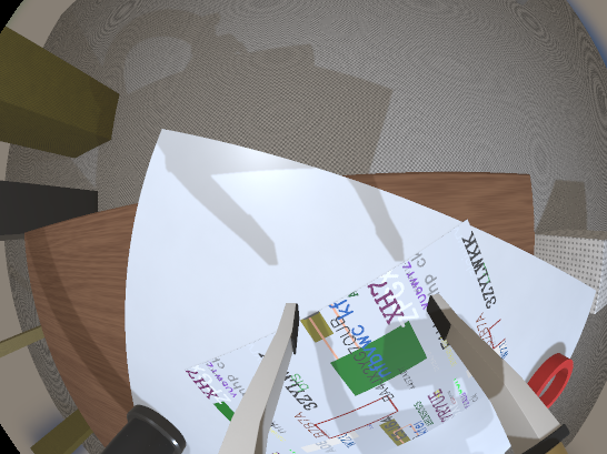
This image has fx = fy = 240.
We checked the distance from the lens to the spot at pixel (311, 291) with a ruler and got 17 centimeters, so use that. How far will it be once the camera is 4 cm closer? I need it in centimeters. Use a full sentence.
Going by the figure you gave, it's 13 cm.

